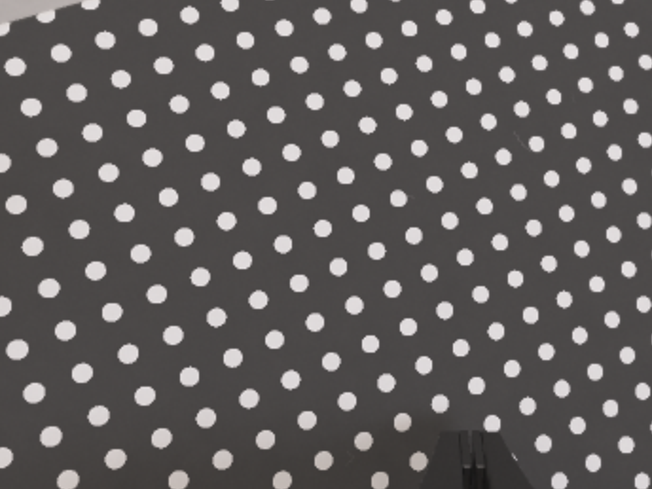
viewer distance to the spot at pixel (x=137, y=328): 168 millimetres.
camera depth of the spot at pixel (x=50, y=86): 172 millimetres.
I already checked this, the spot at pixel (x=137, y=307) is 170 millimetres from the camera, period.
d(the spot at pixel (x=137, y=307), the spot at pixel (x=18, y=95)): 61 millimetres.
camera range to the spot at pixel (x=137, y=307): 170 millimetres.
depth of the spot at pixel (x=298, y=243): 173 millimetres.
